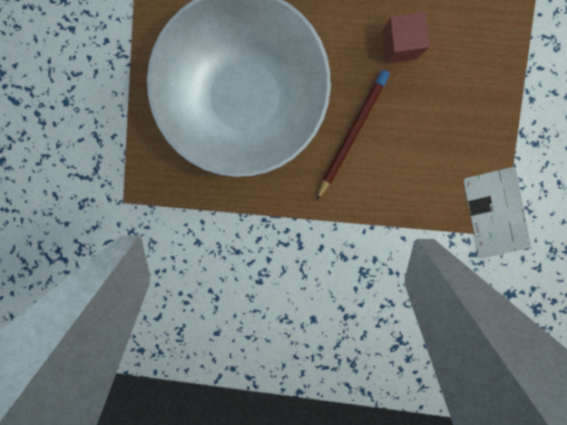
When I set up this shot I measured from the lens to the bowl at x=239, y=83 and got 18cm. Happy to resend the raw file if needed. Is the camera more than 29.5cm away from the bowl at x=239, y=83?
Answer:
no
